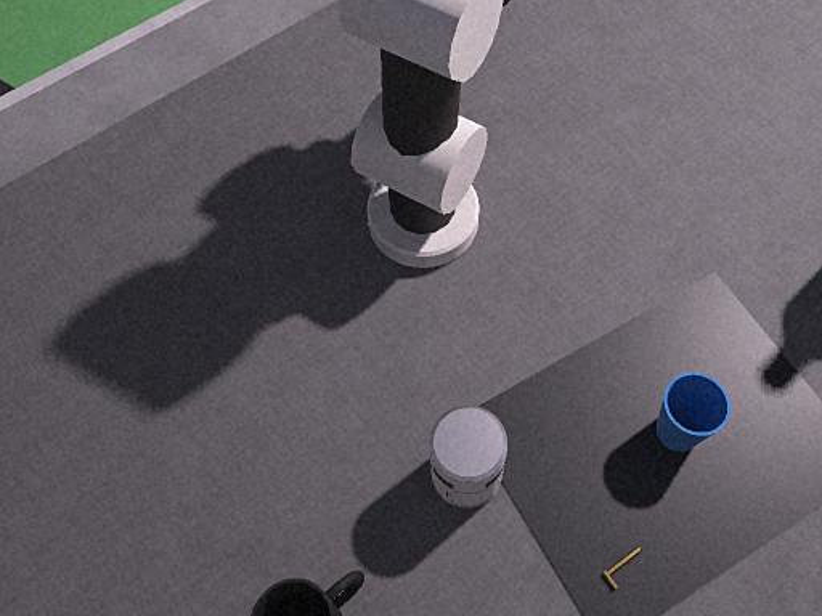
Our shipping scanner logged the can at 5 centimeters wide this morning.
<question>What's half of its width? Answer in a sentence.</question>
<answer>That comes to 2.5 centimeters.</answer>
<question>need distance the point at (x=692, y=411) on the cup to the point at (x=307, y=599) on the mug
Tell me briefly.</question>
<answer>31.9 centimeters</answer>
